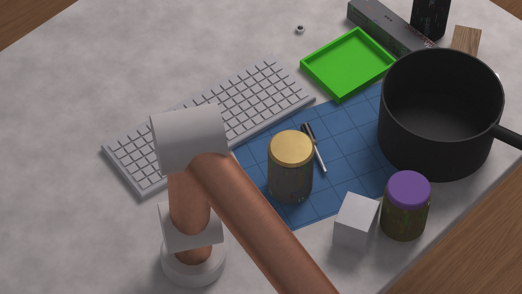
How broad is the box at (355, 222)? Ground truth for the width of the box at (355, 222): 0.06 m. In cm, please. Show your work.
Physical size ≈ 6.0 cm (from the question)
Answer: 6.0 cm
